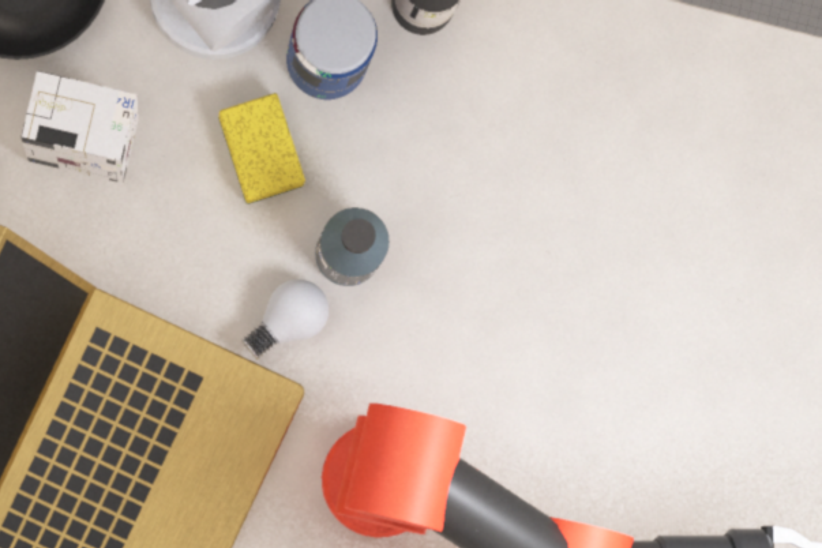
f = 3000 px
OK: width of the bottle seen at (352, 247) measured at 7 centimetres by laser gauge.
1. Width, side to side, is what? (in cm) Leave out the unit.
7
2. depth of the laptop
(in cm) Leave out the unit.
333
